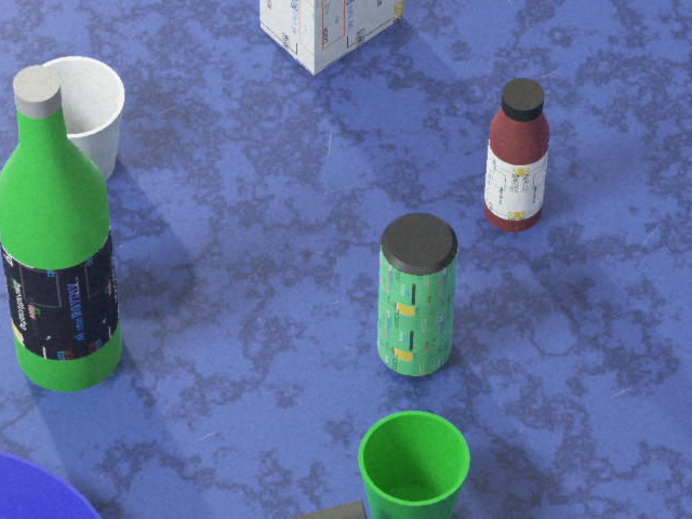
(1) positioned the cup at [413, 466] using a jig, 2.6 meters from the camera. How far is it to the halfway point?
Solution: 1.3 meters.
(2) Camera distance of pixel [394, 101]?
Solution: 2.88 meters.
